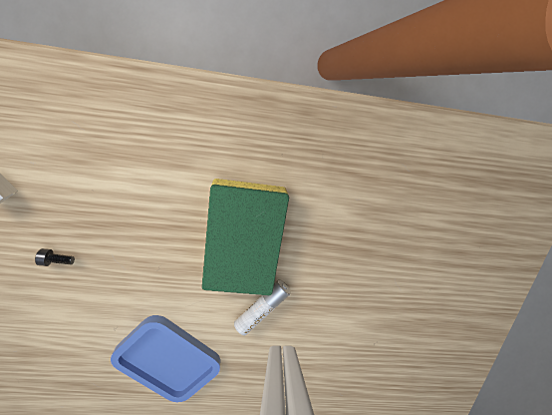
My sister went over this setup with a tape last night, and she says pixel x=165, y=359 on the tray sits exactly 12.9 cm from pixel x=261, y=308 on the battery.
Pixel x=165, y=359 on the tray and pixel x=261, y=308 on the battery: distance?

12.9 cm

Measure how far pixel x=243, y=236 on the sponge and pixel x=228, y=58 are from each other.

88.7 cm

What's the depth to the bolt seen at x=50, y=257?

29.3 cm

